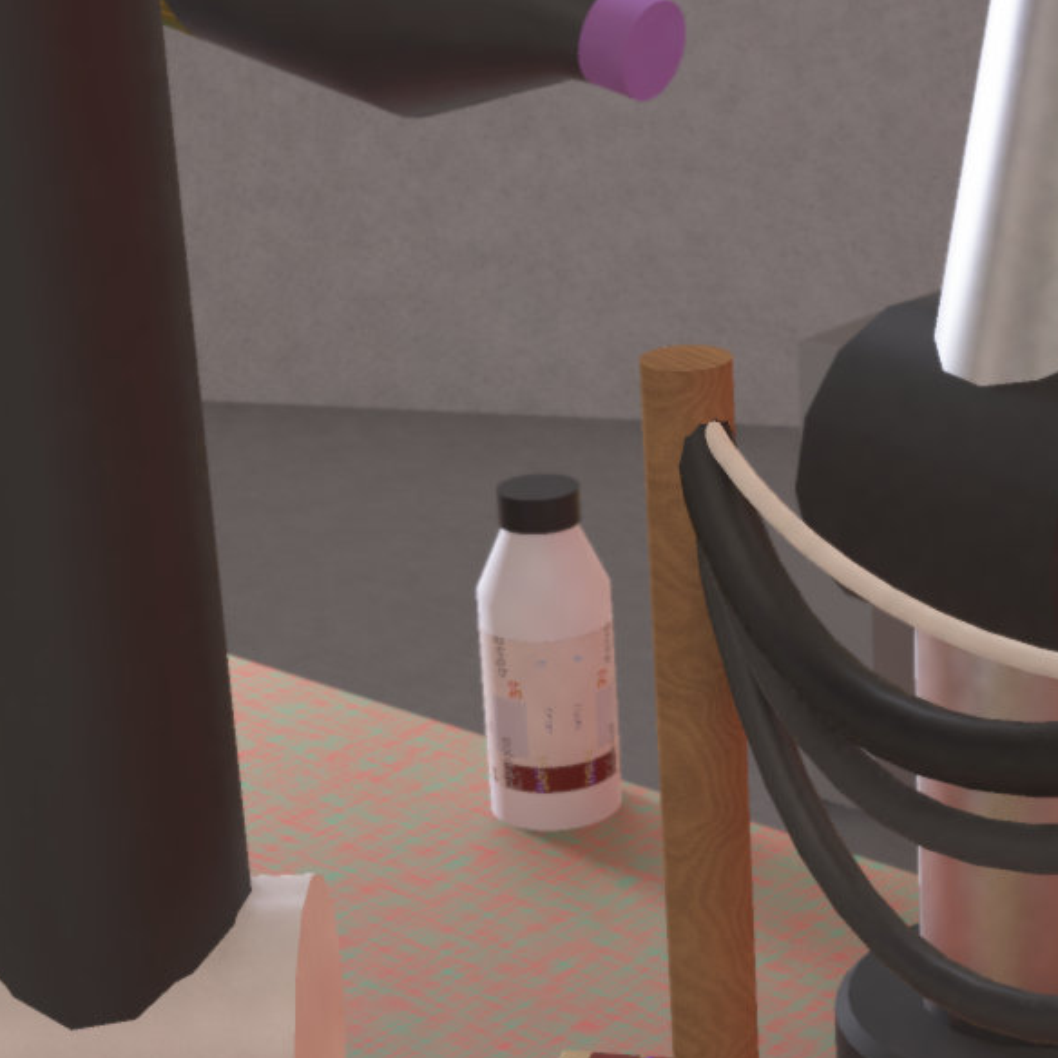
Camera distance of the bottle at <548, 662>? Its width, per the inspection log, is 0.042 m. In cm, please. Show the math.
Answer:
Real span = 4.2 cm, as given
Opposite edges: (483, 655), (613, 647)
Apparent span = sqrt((613 - 483)^2 + (655 - 647)^2) = 130 px
Focal length: about 3080 px
Distance = focal length * real span / apparent span = 3080 * 4.2 / 130 = 99.5 cm
